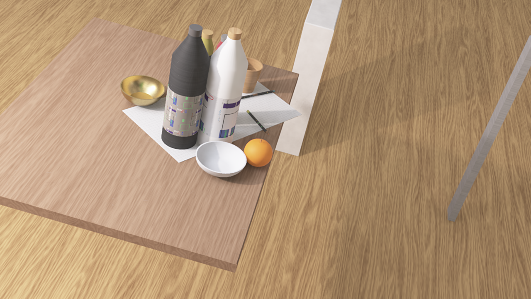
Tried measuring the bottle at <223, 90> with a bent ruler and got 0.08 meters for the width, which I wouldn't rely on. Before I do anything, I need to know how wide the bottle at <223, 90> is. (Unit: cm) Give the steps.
Depth ≈ 163.3 cm
Opposite edges: (206, 84), (242, 90)
Size in the image = √((242 − 206)² + (90 − 84)²) = 36 px
Focal length ≈ 700 px
Actual size = depth × size in the image ÷ focal length = 163.3 × 36 ÷ 700 = 8.4 cm
